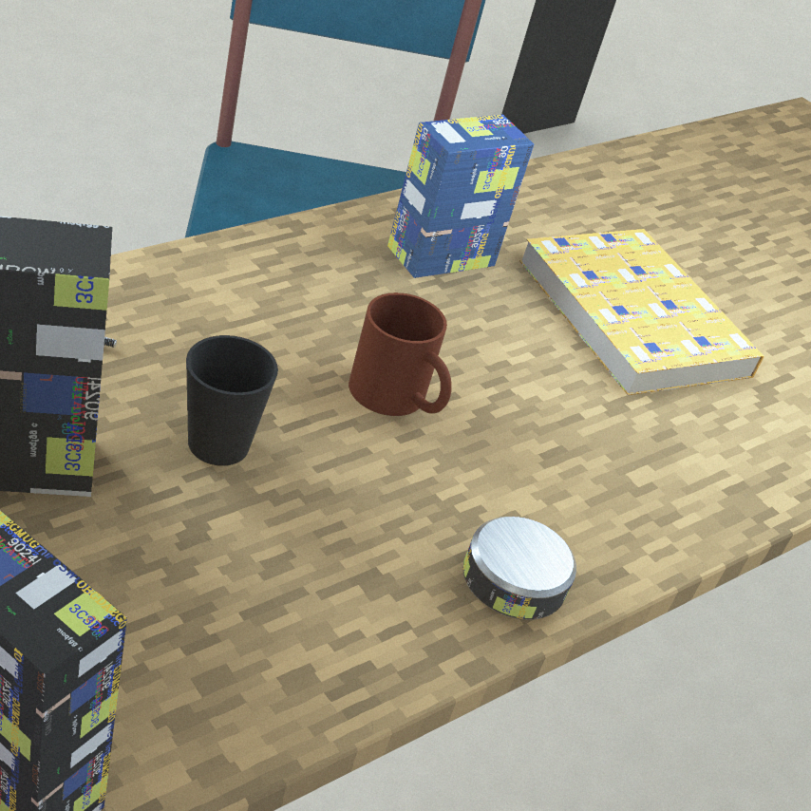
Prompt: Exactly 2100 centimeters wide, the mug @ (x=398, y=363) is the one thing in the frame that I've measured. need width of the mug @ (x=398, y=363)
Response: About 7.4 centimeters, going by the photo. Is 2100 centimeters a typo?

